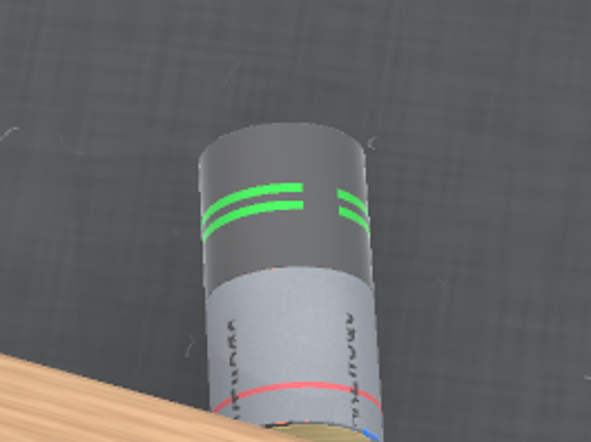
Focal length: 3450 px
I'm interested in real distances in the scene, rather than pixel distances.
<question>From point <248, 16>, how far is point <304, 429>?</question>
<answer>Just about 9 cm.</answer>
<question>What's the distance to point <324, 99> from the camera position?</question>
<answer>56 cm, roughly.</answer>
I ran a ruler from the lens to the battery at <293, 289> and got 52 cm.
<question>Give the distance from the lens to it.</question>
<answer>According to the information above, 52 cm.</answer>
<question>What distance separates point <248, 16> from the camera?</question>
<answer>57 cm from the camera.</answer>
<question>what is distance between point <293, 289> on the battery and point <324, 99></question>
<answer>I get 5 cm.</answer>
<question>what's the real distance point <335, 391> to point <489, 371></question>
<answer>Straight line: 4 cm.</answer>
